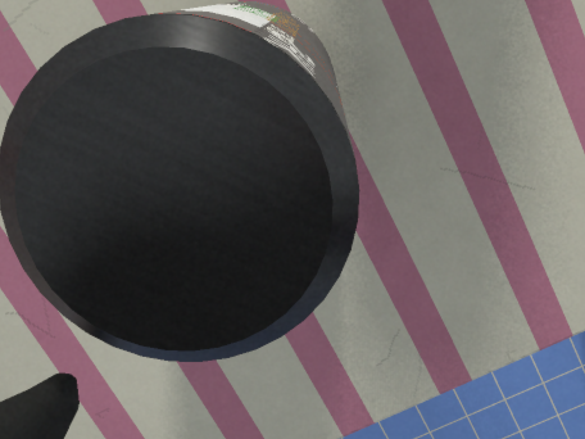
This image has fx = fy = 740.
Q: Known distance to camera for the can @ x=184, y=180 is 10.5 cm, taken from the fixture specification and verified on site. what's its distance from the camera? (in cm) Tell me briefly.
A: It's 10.5 cm away.
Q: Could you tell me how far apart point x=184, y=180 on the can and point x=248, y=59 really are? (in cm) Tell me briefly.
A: 1.9 cm
